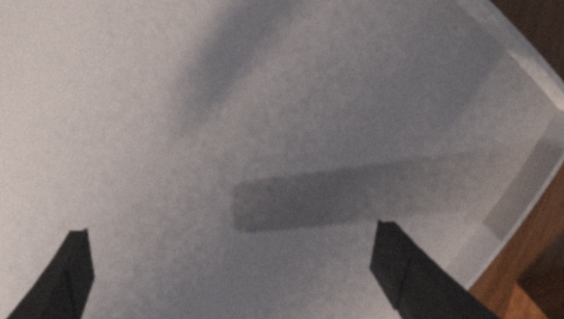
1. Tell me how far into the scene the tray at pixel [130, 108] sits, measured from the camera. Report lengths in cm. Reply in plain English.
Roughly 12.1 cm from the viewpoint.
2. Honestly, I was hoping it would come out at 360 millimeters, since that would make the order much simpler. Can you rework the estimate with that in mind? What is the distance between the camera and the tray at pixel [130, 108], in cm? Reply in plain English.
Maybe 12.1 cm.
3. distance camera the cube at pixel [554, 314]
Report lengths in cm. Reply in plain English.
Close to 14.9 cm.
